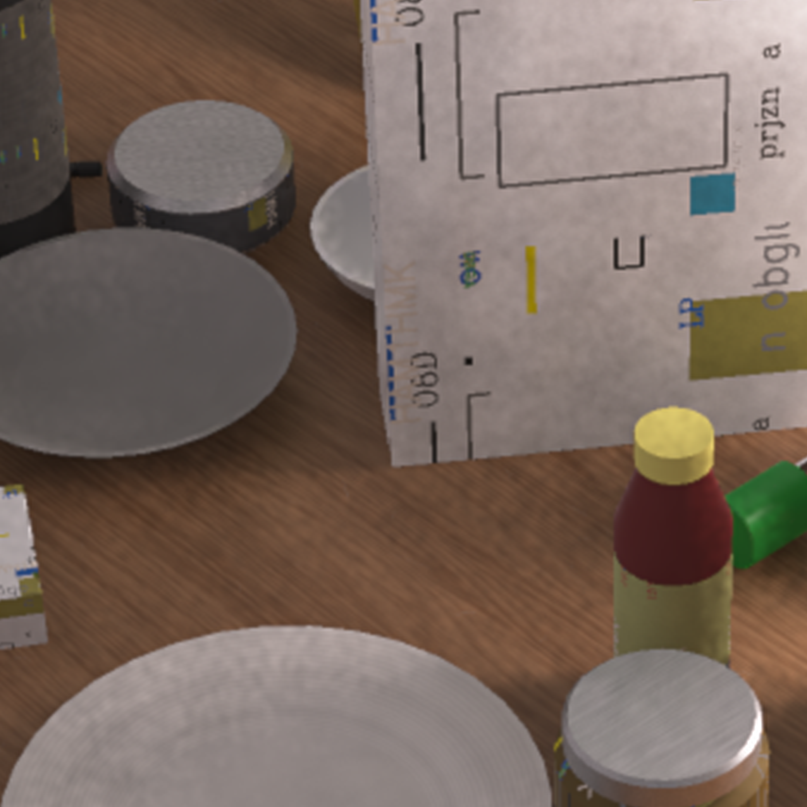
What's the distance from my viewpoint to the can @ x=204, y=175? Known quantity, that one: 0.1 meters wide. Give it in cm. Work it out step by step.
Real size = 10.0 cm (given)
Endpoints: (108, 151), (295, 191)
Apparent size = √((295 - 108)² + (191 - 151)²) = 191 px
Focal length ≈ 4220 px
Distance = focal length · real size / apparent size = 4220 · 10.0 / 191 = 220.9 cm
